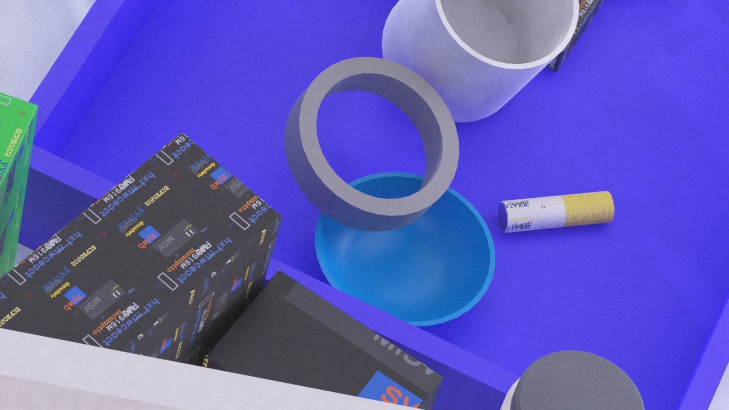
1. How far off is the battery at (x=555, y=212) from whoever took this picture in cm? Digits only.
169.2
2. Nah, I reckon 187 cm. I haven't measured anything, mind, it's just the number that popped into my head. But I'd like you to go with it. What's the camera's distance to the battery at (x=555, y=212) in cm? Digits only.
169.2
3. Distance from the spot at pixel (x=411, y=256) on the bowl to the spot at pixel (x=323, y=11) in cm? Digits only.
17.9
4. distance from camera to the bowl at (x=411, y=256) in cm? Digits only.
167.3
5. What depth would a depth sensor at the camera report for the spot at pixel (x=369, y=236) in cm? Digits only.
167.5
